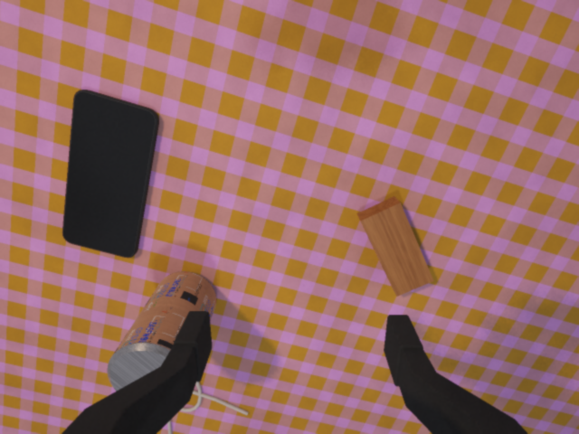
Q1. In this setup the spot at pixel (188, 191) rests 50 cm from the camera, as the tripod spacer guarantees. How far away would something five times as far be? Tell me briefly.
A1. That comes to 250 cm.

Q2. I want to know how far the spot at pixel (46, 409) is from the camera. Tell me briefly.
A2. 64 cm from the camera.

